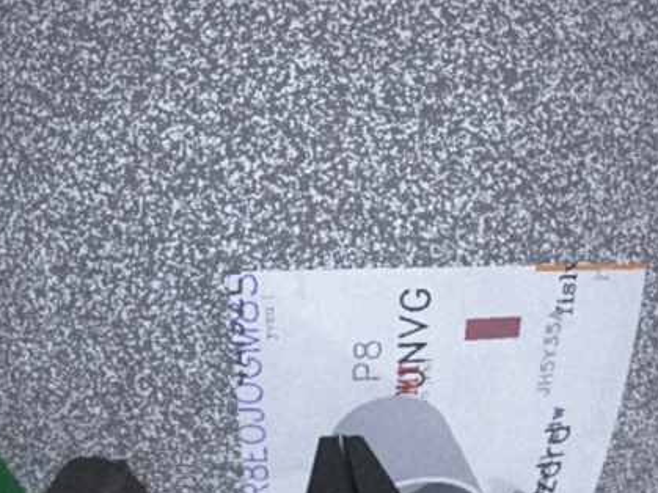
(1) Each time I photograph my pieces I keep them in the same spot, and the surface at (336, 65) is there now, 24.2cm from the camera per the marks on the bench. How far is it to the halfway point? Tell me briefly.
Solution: Going by the figure you gave, it's 12.1cm.
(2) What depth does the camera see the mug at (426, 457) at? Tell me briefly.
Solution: 21.8cm.
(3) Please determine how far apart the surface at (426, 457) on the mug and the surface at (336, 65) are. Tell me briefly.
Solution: I get 19.9cm.
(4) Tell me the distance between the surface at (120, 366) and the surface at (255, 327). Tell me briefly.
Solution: Straight line: 8.6cm.
